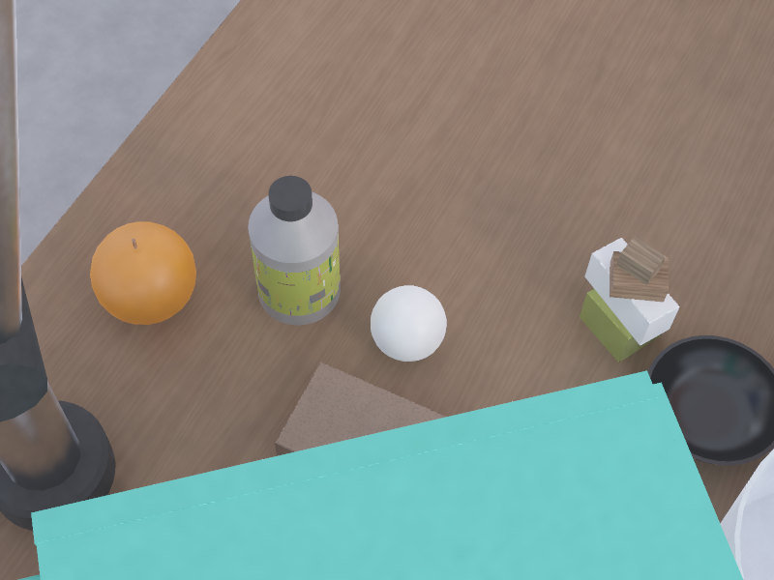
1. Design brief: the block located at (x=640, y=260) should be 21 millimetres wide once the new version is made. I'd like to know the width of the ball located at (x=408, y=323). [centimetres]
5.5
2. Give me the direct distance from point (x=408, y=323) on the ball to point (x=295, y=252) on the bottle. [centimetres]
9.7
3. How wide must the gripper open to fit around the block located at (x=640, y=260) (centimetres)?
2.7
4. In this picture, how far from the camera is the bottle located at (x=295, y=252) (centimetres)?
82.9
